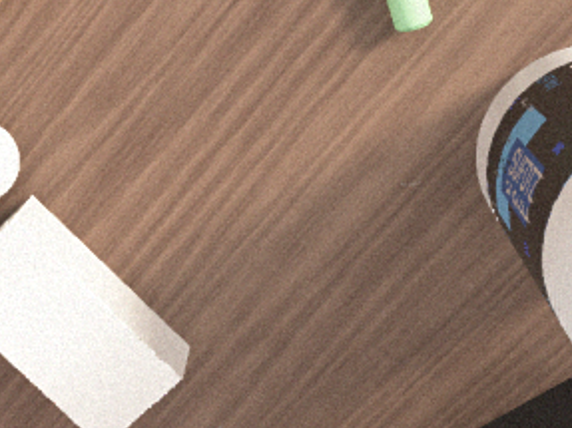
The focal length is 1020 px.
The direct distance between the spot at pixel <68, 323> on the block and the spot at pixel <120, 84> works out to 64 mm.
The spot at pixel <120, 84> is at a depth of 262 mm.
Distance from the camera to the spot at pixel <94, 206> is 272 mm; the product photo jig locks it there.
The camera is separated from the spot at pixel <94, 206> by 272 mm.
